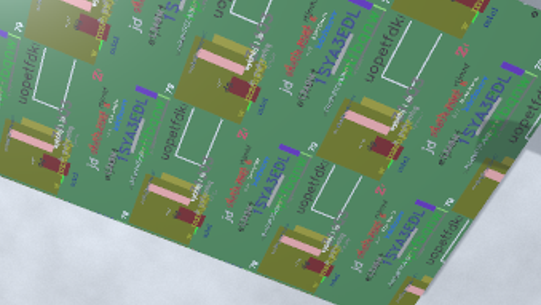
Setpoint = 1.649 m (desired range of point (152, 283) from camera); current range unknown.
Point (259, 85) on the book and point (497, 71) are 0.087 m apart.
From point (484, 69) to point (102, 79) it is 0.143 m.
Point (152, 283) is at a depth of 0.284 m.
